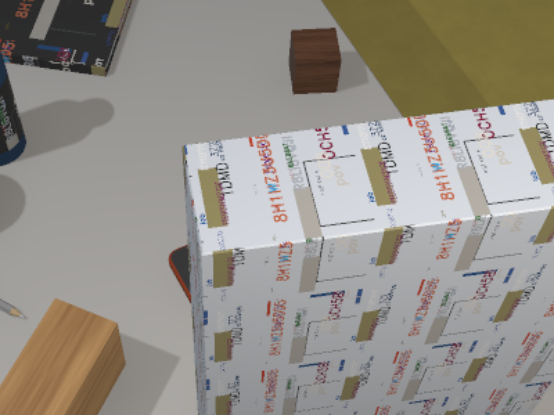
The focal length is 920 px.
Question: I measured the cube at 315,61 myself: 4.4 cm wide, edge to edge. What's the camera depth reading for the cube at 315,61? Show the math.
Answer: Real size ~ 4.4 cm (as stated)
Endpoints: (288, 62), (341, 59)
Size in pixels = sqrt((341 - 288)**2 + (62 - 59)**2) = 53 px
Depth = focal length * real size / size in pixels = 920 * 4.4 / 53 = 76.4 cm
